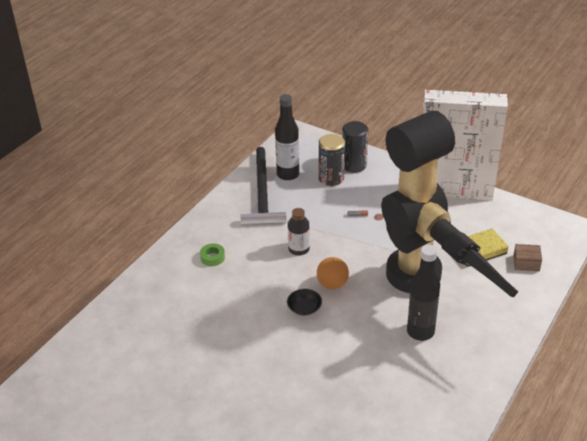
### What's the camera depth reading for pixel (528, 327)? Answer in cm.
190

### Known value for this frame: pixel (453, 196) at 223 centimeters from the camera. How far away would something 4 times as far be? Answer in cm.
892

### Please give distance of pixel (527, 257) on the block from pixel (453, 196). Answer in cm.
29

